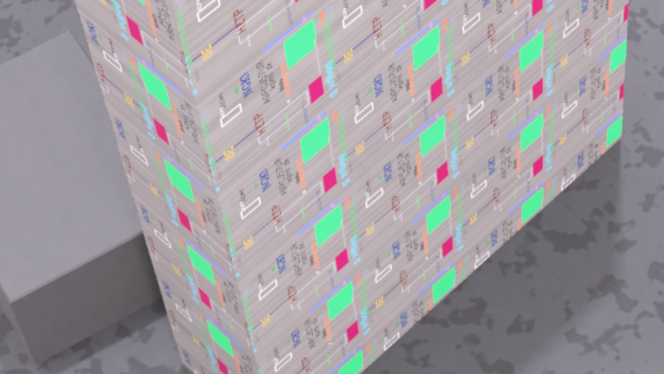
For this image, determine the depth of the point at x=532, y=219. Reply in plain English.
Estimated at 85.9 centimetres.

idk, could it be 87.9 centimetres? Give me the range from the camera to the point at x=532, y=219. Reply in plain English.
It's about 85.9 centimetres away.

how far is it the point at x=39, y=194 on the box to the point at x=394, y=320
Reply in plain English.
Roughly 14.9 centimetres.

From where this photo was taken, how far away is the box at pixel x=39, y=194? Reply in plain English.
82.5 centimetres, roughly.

